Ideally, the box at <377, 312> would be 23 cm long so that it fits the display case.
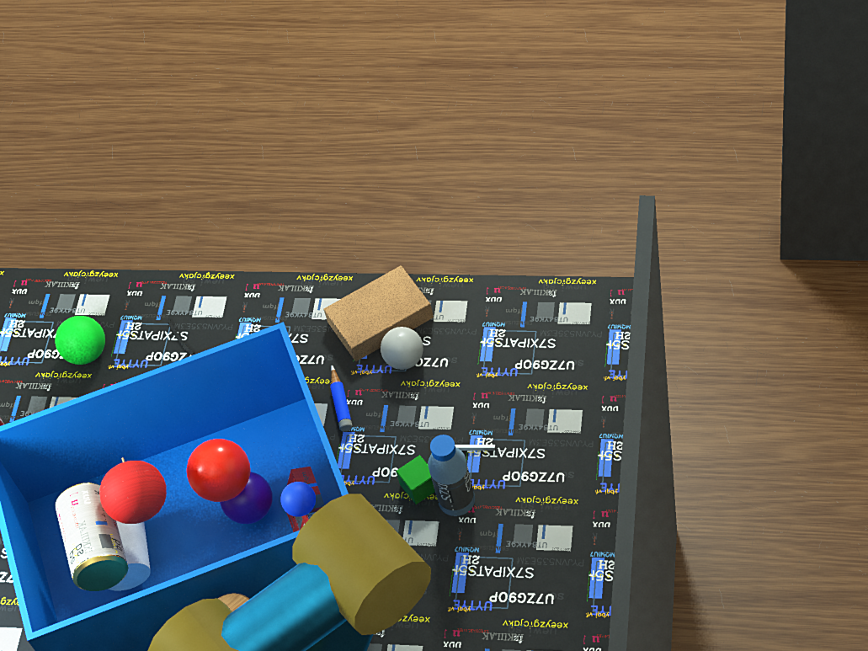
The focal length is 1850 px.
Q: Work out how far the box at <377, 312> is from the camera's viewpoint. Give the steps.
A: Real size ≈ 12.7 cm
Edge pixels: (337, 336), (419, 290)
Apparent size = sqrt((419 - 337)^2 + (336 - 290)^2) = 94 px
Distance from the camera = focal length * real size / apparent size = 1850 * 12.7 / 94 = 249.9 cm
